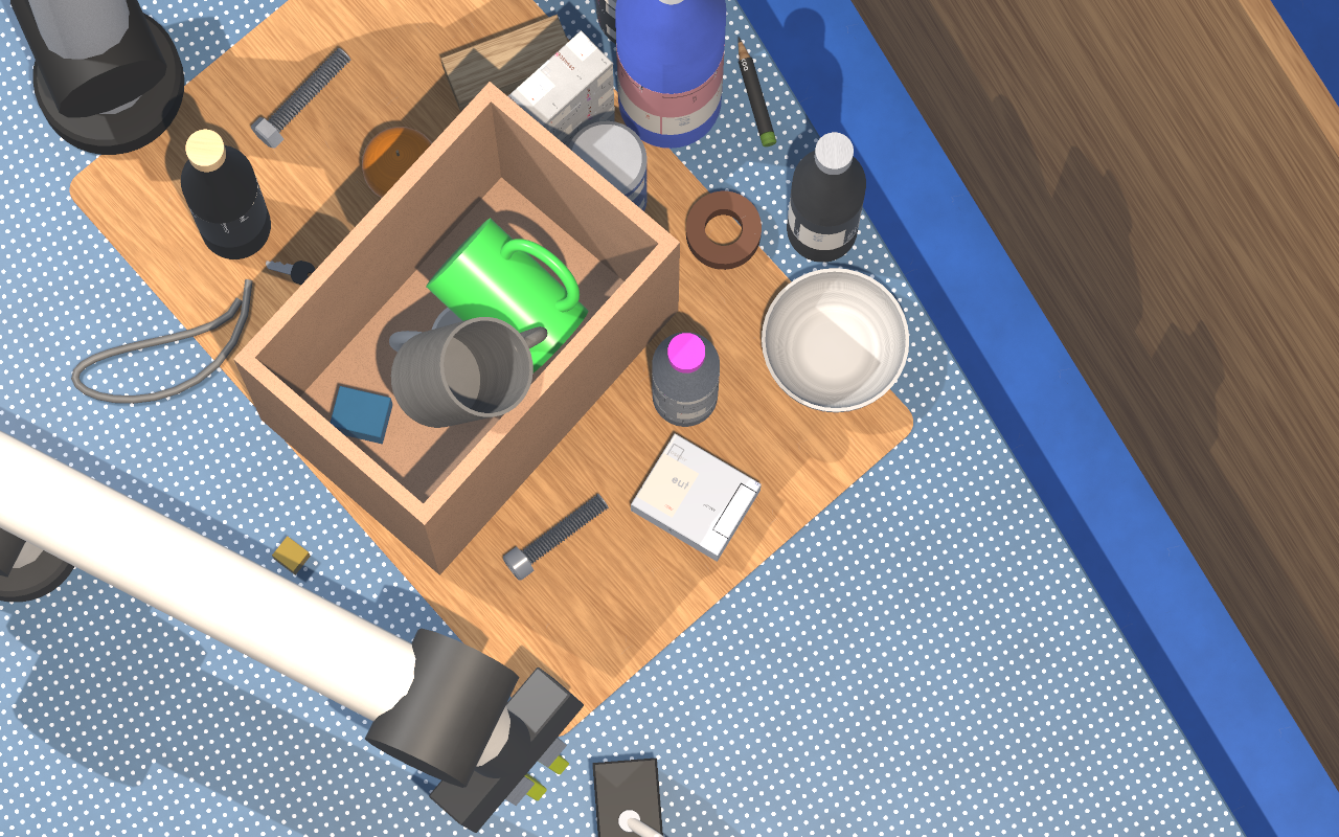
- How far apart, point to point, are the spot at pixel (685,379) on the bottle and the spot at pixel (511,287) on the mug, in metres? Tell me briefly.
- That's roughly 0.16 m.
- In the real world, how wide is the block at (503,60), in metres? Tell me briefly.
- Roughly 0.05 m.
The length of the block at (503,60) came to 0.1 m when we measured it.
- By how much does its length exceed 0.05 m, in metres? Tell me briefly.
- Going by the figure you gave, it's 0.05 m.
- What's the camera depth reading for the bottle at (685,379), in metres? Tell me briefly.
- 2.96 m from the camera.
